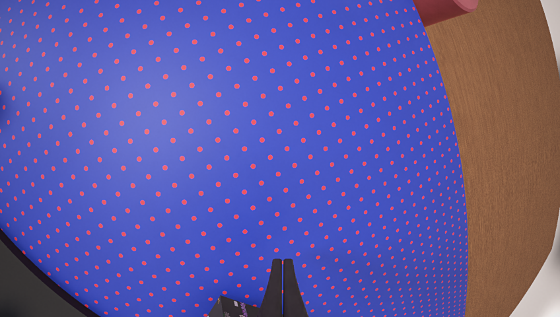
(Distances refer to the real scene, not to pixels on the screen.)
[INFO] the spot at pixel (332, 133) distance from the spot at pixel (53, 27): 0.24 m.
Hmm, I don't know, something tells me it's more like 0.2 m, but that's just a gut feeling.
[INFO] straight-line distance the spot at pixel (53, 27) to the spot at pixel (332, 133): 0.24 m.
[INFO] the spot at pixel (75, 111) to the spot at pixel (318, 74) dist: 0.18 m.
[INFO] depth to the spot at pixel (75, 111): 0.14 m.
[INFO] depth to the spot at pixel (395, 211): 0.22 m.
